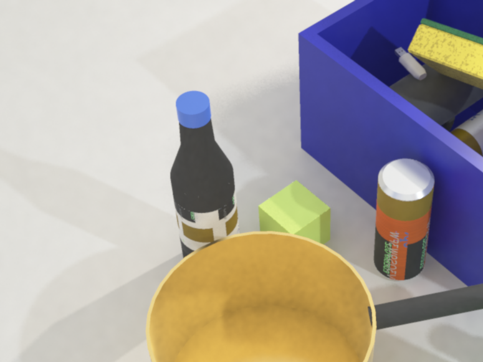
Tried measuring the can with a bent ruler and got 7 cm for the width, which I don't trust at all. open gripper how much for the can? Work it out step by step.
Distance from the camera ≈ 105.4 cm
Edges: (375, 218), (429, 221)
Size in the image = √((429 - 375)² + (221 - 218)²) = 54 px
Focal length ≈ 1090 px
True size = distance from the camera · size in the image / focal length = 105.4 · 54 / 1090 = 5.2 cm
